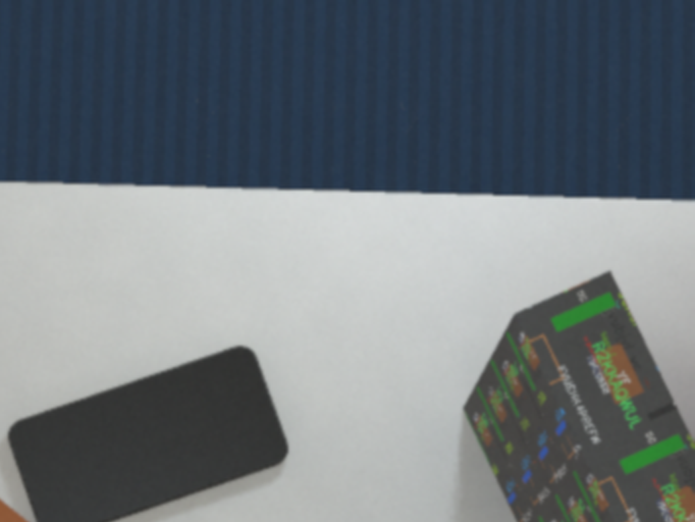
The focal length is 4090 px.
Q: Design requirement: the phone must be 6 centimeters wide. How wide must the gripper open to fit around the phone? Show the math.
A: Depth ~ 245.6 cm
Endpoints: (128, 384), (168, 501)
Span in the image = sqrt((168 - 128)**2 + (501 - 384)**2) = 124 px
Real span = depth * span in the image / focal length = 245.6 * 124 / 4090 = 7.4 cm
